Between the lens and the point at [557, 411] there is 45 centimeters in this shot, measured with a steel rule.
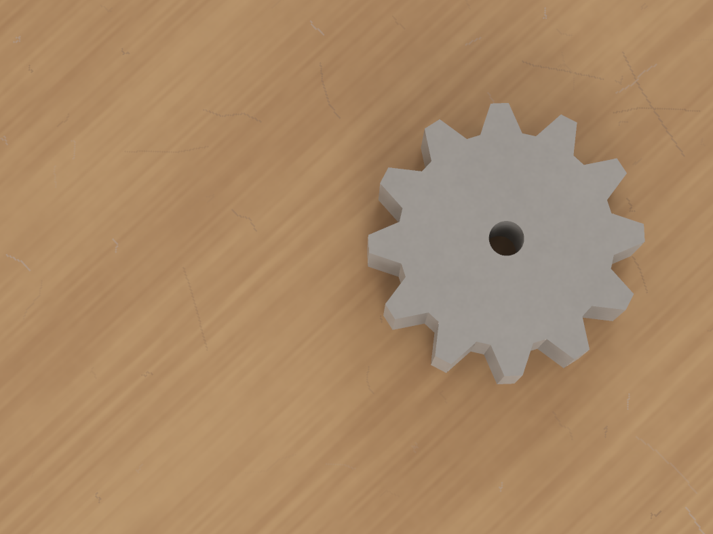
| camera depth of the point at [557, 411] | 45 centimeters. |
